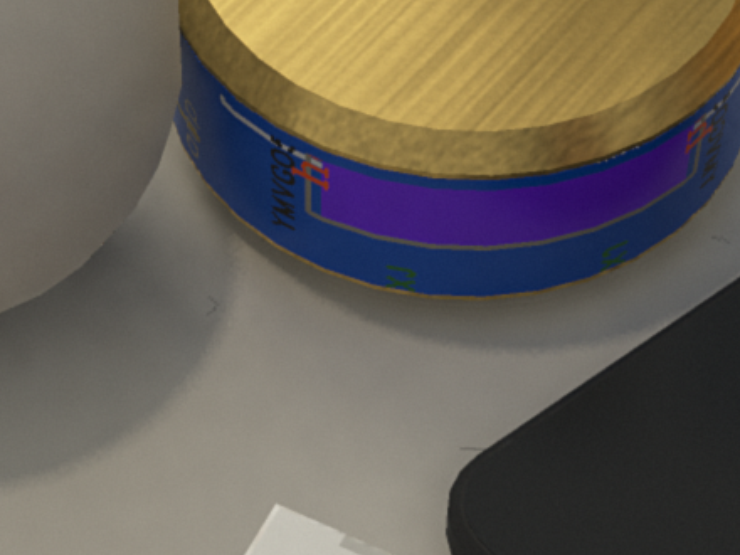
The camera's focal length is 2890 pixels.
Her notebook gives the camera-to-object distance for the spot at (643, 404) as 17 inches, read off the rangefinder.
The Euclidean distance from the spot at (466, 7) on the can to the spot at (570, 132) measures 1 inch.
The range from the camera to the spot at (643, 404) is 17 inches.
